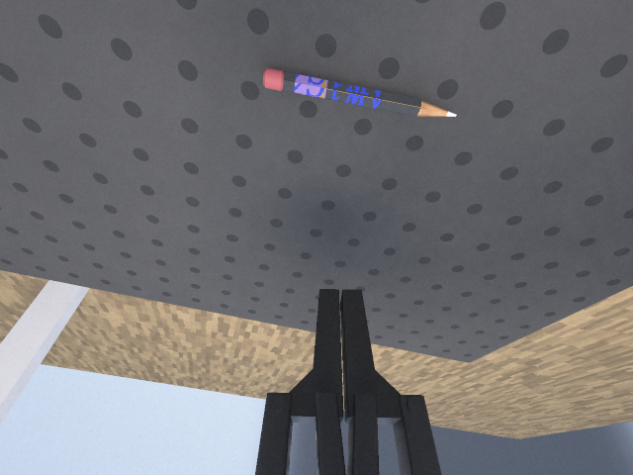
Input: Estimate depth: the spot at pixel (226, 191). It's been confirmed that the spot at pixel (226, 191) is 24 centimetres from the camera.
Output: 24 centimetres
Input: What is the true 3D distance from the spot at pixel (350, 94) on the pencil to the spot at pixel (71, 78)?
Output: ~16.6 centimetres
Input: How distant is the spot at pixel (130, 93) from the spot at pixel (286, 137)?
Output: ~9.7 centimetres
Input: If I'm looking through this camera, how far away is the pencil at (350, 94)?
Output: ~16.6 centimetres
